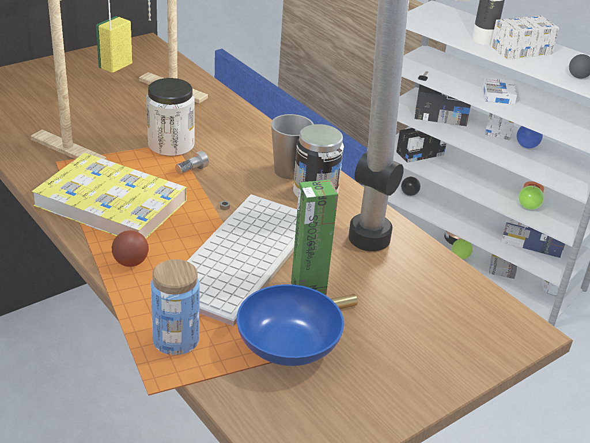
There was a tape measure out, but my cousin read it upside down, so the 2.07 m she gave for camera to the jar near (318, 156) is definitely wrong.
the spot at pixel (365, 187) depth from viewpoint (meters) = 1.4
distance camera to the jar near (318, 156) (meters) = 1.48
